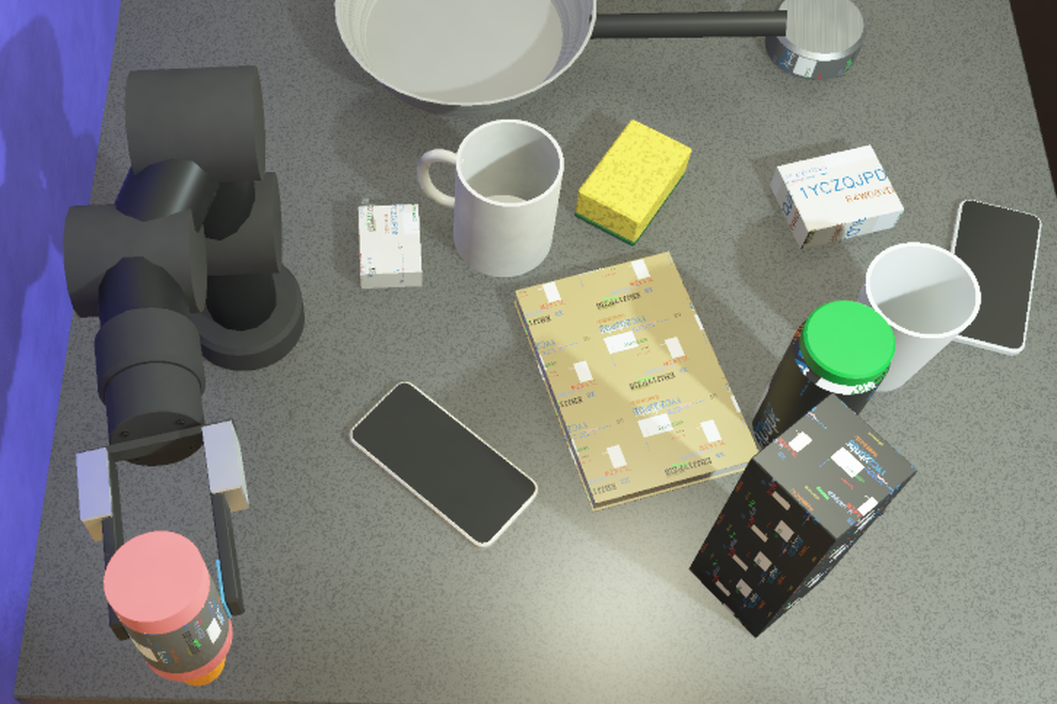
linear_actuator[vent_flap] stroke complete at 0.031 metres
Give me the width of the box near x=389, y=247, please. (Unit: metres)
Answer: 0.051 metres or so.
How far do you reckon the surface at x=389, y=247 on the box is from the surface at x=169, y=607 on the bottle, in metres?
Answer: About 0.513 metres apart.
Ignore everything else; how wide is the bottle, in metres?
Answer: Around 0.049 metres across.
